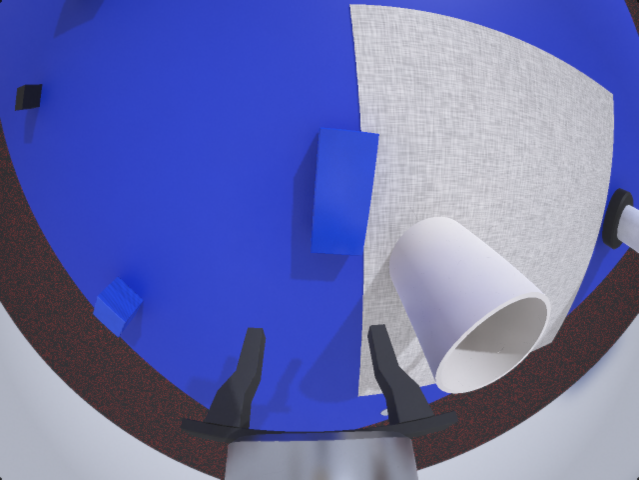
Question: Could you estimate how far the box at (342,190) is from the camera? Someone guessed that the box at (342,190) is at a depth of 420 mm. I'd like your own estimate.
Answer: approximately 146 mm

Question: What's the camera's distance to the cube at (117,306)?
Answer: approximately 178 mm

